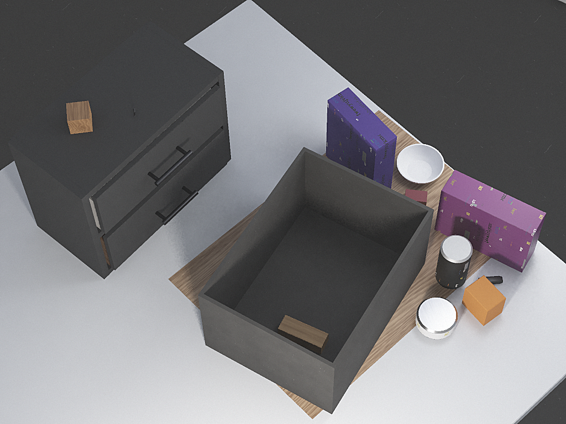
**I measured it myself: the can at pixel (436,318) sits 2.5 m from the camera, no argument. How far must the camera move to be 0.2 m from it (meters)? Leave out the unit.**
2.3

